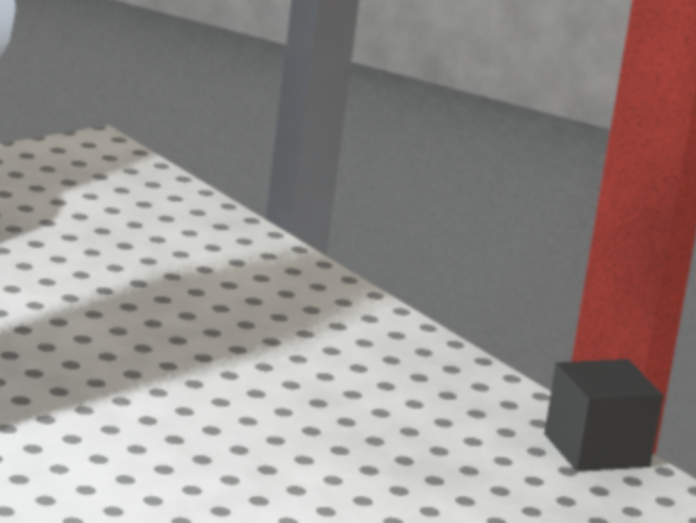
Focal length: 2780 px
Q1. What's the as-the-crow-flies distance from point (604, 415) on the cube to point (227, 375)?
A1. 0.19 metres

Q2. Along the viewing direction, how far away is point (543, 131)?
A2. 4.4 metres

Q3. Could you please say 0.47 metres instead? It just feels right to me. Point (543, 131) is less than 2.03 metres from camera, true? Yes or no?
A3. no

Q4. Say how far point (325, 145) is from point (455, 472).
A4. 1.38 metres

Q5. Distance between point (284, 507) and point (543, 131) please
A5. 3.2 metres

